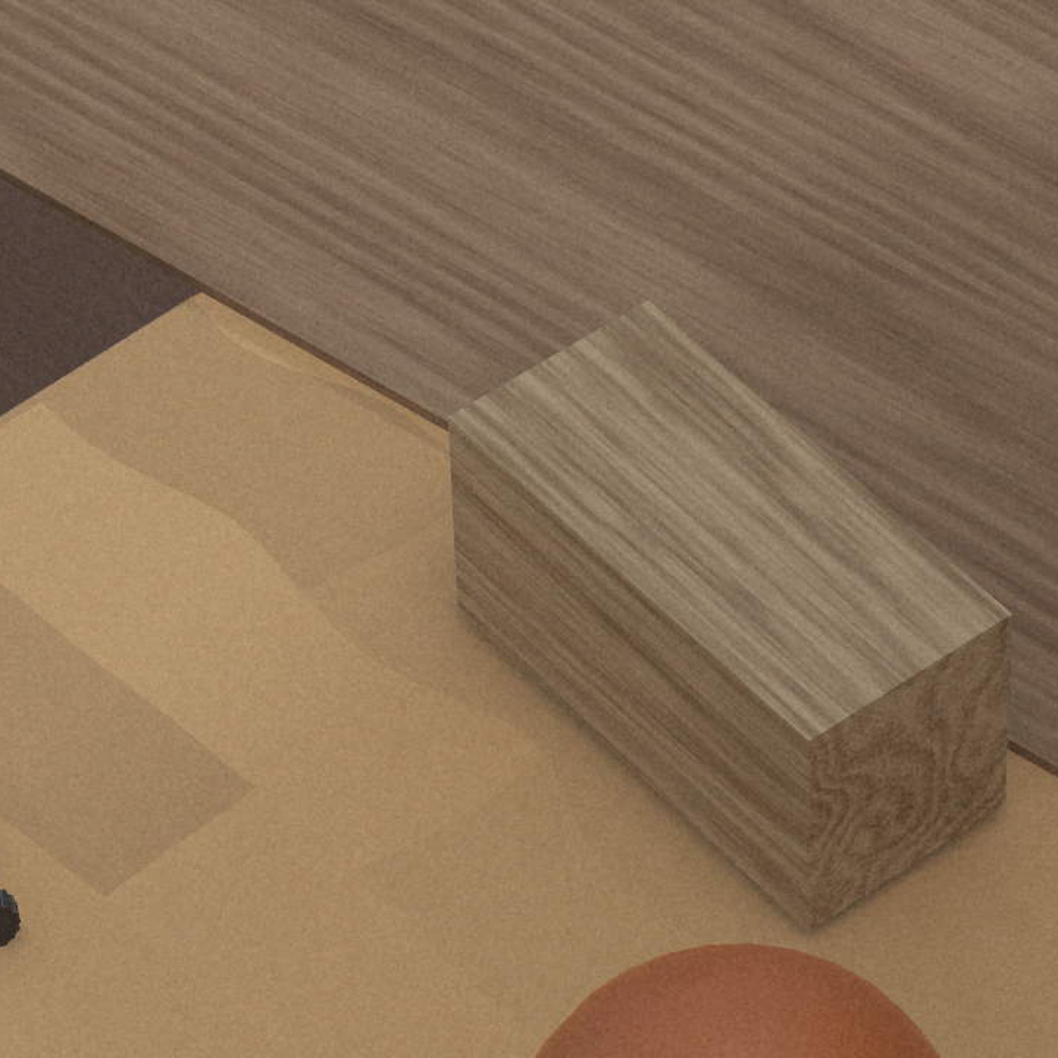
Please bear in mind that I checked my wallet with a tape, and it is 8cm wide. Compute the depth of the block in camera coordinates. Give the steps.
Real span ≈ 5.0 cm
Edges: (605, 742), (850, 475)
Span in pixels = √((850 - 605)² + (742 - 475)²) = 362 px
Focal length ≈ 6930 px
Depth = focal length × real span / span in pixels = 6930 × 5.0 / 362 = 95.7 cm
